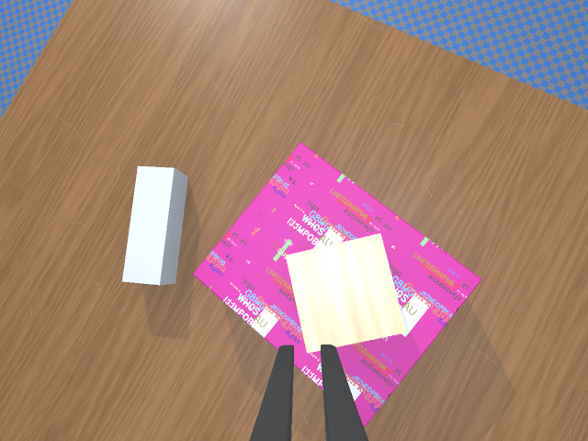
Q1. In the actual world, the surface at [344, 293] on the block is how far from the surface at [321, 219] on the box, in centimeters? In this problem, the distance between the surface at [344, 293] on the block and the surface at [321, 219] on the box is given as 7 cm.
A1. 7 cm

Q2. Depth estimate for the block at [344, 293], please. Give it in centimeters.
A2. 20 cm

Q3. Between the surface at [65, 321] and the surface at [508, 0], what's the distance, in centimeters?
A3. 130 cm

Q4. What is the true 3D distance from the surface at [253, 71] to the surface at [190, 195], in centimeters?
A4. 12 cm

